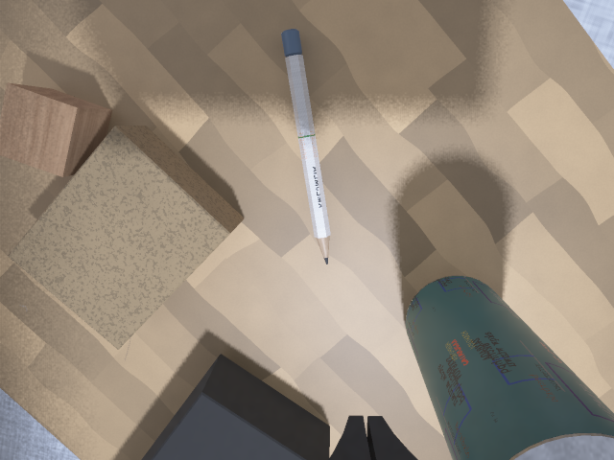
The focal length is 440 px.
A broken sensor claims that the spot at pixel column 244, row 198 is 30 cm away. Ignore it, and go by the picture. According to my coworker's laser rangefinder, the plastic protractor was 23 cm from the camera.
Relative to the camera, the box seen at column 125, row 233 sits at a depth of 20.9 cm.
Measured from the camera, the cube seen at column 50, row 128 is 20.2 cm away.
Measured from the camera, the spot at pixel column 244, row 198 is 23.8 cm away.
